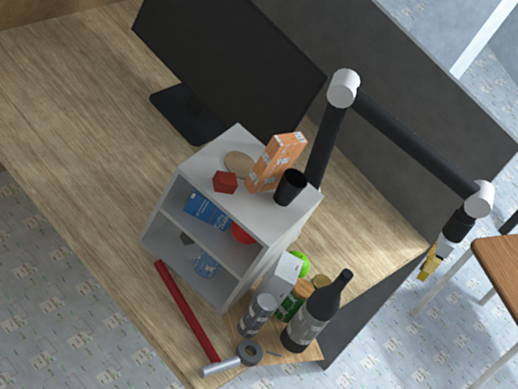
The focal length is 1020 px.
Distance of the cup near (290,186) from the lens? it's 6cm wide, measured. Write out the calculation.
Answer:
Real span: about 6.0 cm, as given
Edge pixels: (280, 179), (297, 195)
Span in the image = sqrt((297 - 280)^2 + (195 - 179)^2) = 23 px
Depth = focal length * real span / span in the image = 1020 * 6.0 / 23 = 266.1 cm
